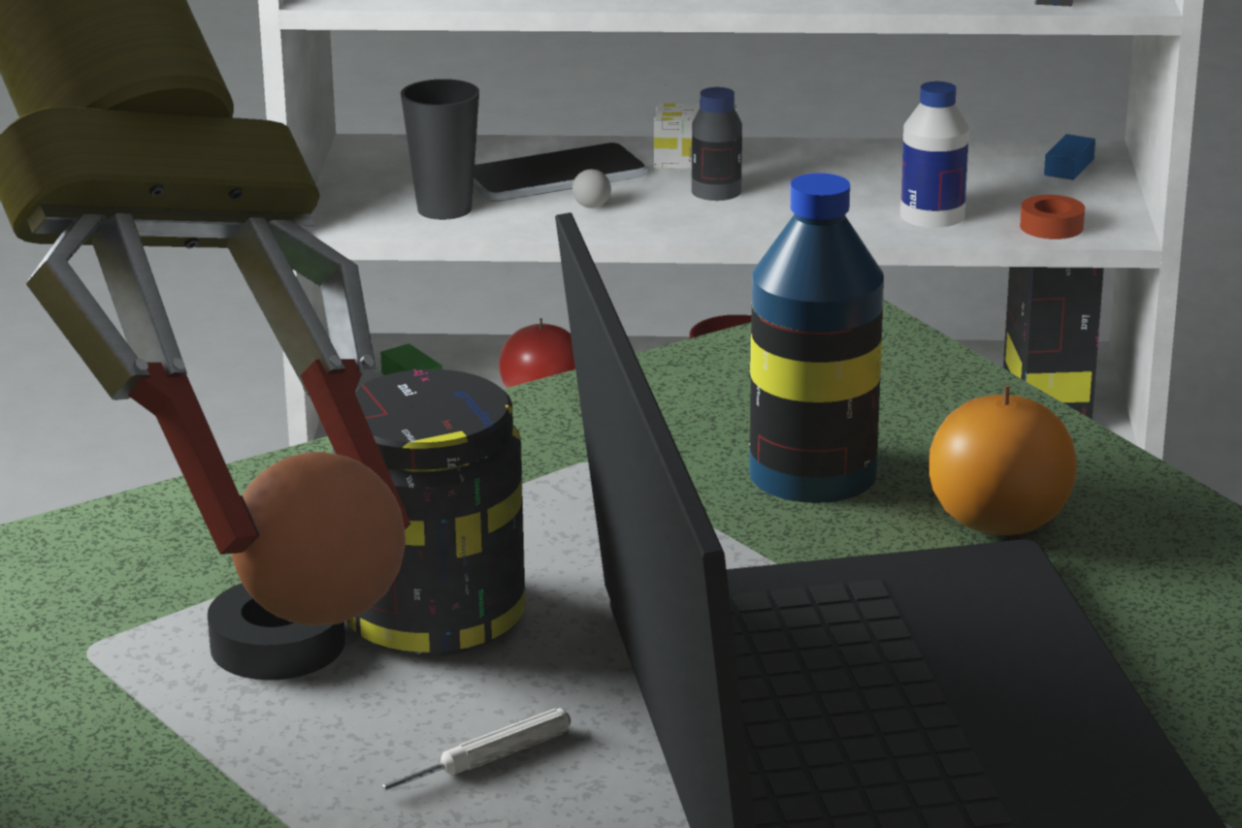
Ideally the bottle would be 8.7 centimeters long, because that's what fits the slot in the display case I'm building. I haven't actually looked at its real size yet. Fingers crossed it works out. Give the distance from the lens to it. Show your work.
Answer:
True size ≈ 17.1 cm
Endpoints: (812, 502), (820, 173)
Size in pixels = √((820 − 812)² + (502 − 173)²) = 329 px
Focal length ≈ 2760 px
Distance from the camera = focal length × true size / size in pixels = 2760 × 17.1 / 329 = 143.5 cm
